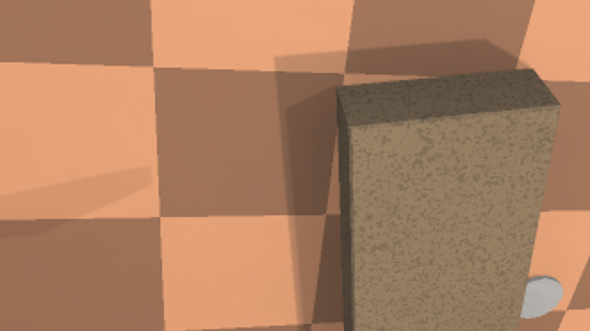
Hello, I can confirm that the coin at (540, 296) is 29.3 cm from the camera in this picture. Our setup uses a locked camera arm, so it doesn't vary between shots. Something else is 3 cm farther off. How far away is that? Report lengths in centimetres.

32.3

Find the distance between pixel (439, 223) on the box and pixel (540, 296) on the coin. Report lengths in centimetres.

9.2

